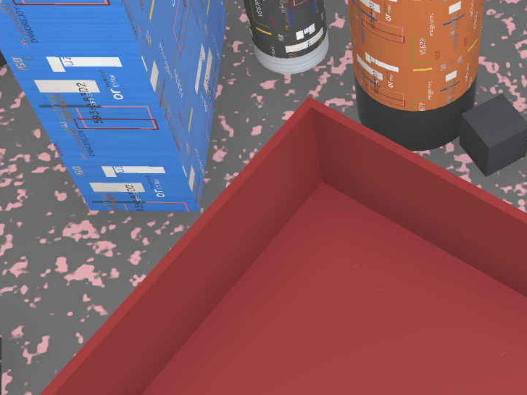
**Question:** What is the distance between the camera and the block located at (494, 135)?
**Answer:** It's 55.3 centimetres away.

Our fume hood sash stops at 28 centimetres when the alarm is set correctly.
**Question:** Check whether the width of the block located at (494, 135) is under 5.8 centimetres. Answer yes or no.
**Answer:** yes

